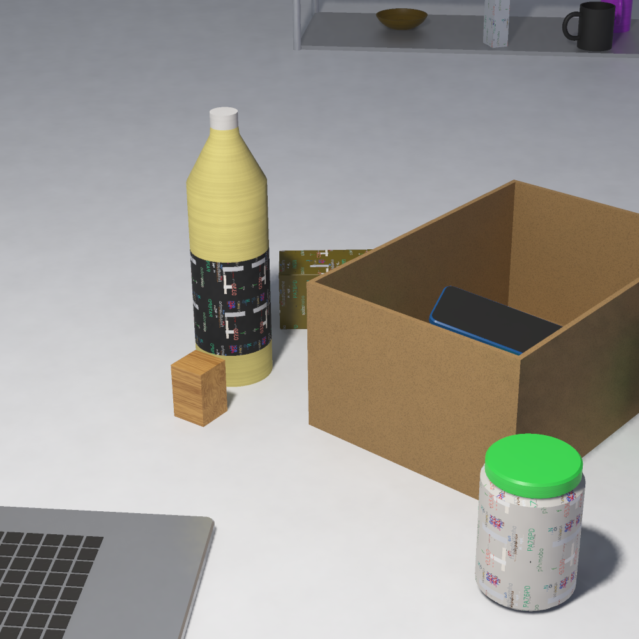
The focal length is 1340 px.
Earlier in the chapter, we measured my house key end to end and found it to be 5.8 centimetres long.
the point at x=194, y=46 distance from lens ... 280.9 centimetres
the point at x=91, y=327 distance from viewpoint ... 166.1 centimetres
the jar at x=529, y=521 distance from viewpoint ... 111.9 centimetres
